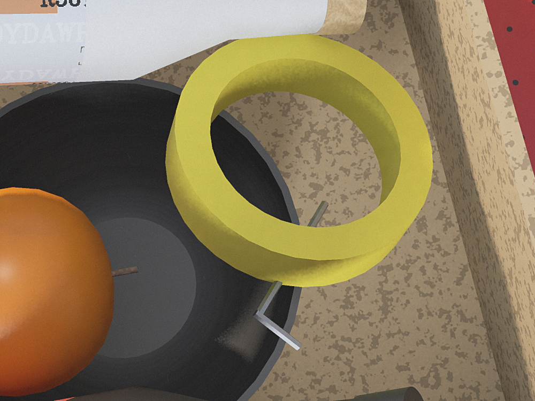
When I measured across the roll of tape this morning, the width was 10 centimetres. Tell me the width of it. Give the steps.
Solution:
Actual size ≈ 10.0 cm (your figure)
No estimate is needed, so the answer is 10.0 cm.
